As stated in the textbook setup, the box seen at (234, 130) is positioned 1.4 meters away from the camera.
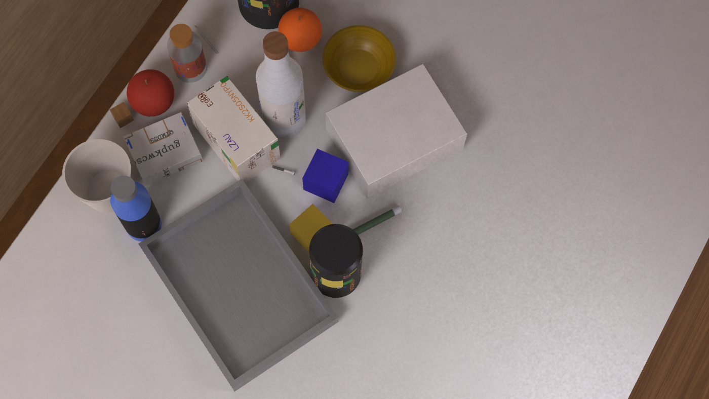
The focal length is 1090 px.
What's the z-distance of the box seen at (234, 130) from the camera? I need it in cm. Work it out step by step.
Depth ≈ 140.0 cm (your figure)
Answer: 140.0 cm
